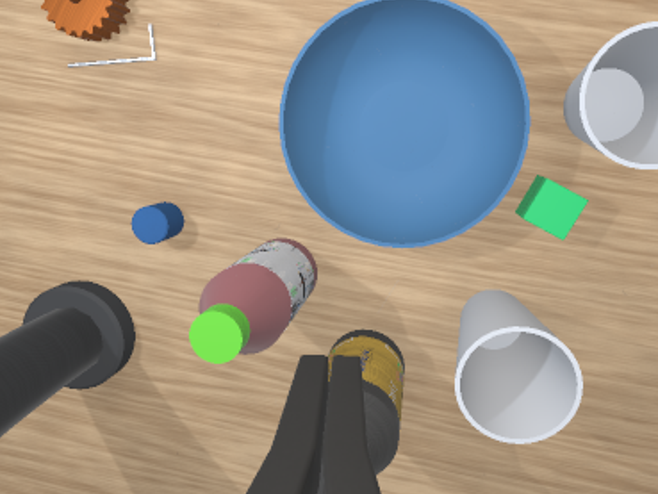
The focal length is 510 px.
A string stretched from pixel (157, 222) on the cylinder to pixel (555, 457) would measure 36.6 cm.
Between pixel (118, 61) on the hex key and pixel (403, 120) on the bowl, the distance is 22.7 cm.
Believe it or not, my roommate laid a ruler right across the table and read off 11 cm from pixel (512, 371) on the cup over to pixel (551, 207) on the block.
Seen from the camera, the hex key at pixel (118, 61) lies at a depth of 36.9 cm.
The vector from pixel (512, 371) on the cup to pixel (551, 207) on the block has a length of 11 cm.
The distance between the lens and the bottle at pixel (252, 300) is 28 cm.
